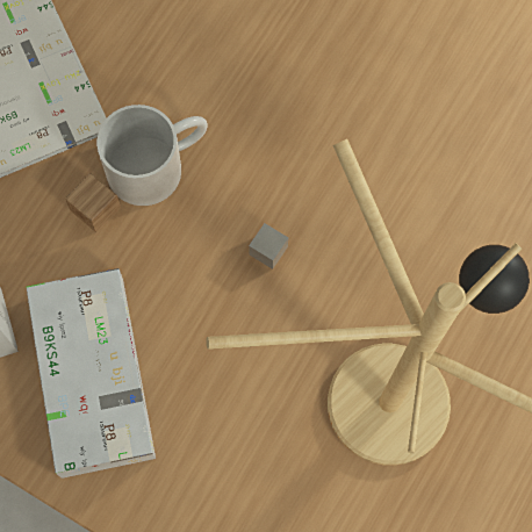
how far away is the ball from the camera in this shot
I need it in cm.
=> ~91.6 centimeters
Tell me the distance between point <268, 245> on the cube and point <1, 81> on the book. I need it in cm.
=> ~34.5 centimeters
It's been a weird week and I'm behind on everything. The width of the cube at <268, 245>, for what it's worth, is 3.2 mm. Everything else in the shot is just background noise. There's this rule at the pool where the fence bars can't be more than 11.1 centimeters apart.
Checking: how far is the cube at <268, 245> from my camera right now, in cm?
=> ~116.5 centimeters
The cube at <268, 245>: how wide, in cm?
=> 3.2 mm can't be right. It looks like about 3.2 centimeters.
